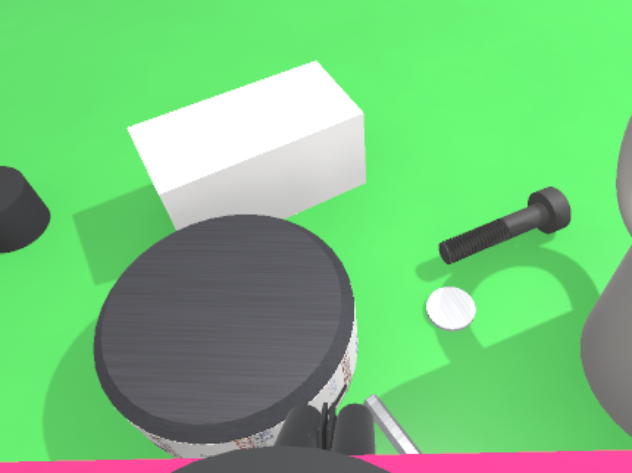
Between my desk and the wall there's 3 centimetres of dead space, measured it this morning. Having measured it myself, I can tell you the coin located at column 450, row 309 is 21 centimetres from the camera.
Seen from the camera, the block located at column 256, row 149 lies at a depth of 22 centimetres.
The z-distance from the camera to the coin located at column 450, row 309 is 21 centimetres.
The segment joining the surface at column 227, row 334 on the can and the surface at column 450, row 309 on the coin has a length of 9 centimetres.
